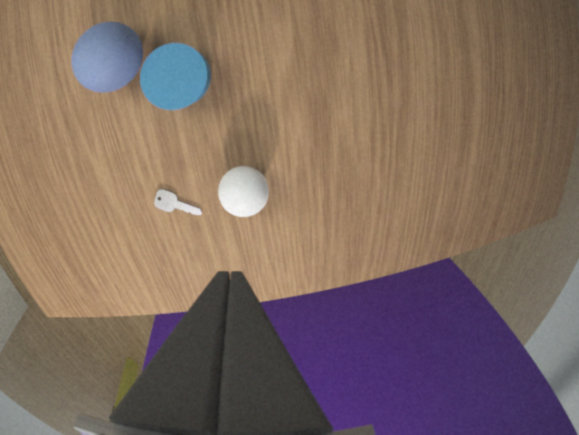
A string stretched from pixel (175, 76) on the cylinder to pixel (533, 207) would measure 0.57 metres.
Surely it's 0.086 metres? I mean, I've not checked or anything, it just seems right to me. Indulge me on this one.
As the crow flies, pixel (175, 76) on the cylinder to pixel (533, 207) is 0.57 metres.
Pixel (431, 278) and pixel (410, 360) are 0.319 metres apart.
